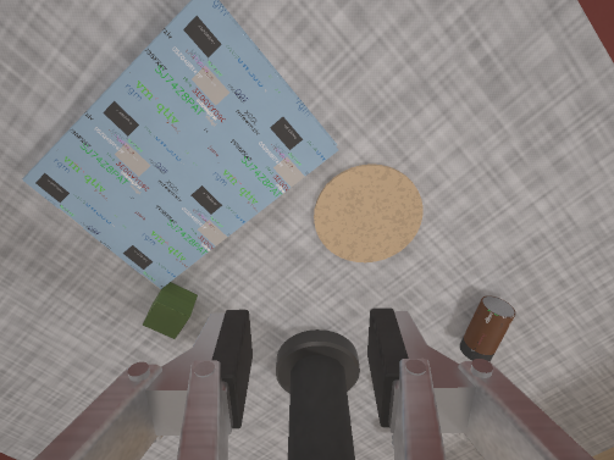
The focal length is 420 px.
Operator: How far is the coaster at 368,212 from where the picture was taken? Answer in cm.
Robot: 37 cm
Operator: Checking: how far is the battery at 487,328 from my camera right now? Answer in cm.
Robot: 40 cm
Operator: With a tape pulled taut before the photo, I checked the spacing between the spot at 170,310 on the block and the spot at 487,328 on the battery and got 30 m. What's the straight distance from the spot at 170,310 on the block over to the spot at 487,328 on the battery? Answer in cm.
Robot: I think there's been a mix-up: it looks like 30 cm, not 30 m.
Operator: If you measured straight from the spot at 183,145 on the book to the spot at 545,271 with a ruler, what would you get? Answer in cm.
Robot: 35 cm
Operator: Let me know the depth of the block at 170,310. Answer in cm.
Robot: 38 cm
